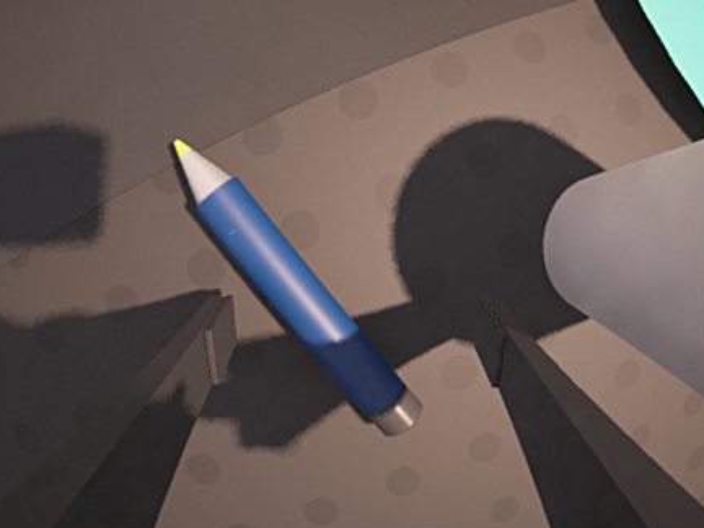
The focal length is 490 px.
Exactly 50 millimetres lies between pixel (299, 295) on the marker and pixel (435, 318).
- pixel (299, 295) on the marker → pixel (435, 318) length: 50 millimetres
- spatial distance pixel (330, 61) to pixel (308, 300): 78 millimetres
